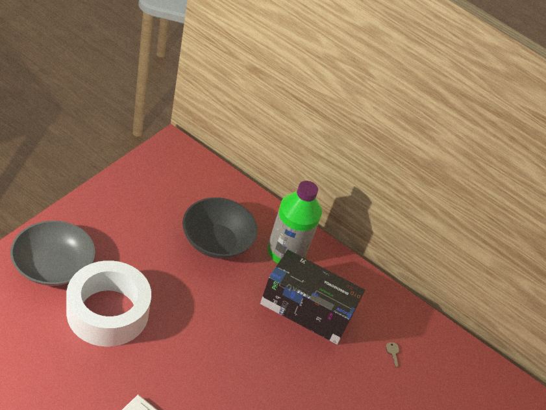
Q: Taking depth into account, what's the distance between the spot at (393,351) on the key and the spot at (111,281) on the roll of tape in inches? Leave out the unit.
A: 17
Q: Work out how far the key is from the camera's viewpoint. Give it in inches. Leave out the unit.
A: 47.4
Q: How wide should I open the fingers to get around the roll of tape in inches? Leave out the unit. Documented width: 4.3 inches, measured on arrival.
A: 4.3
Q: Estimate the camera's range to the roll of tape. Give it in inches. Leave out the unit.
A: 44.2
